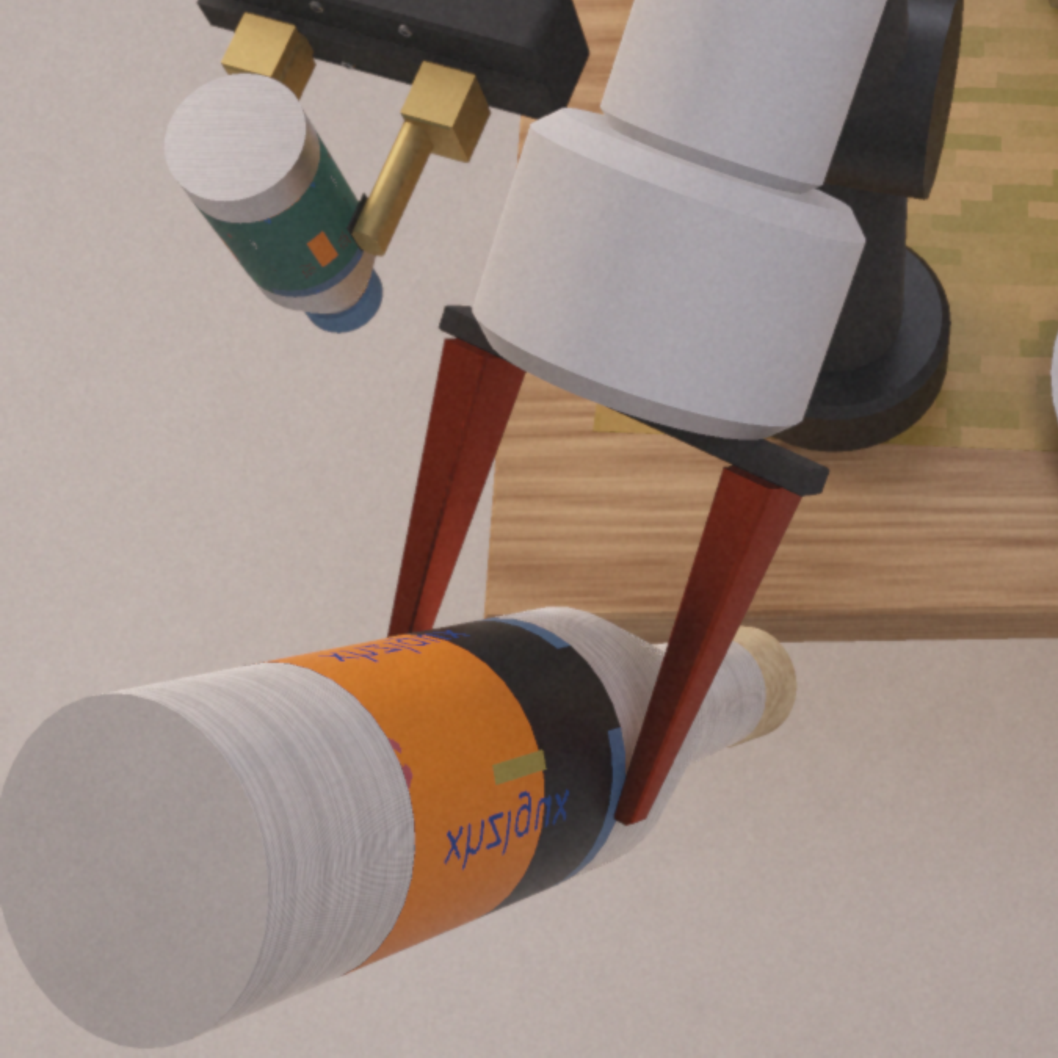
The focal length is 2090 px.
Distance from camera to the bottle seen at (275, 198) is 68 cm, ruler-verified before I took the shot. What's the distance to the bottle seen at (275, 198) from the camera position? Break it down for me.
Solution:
Depth = 68.0 cm (given)
Answer: 68.0 cm
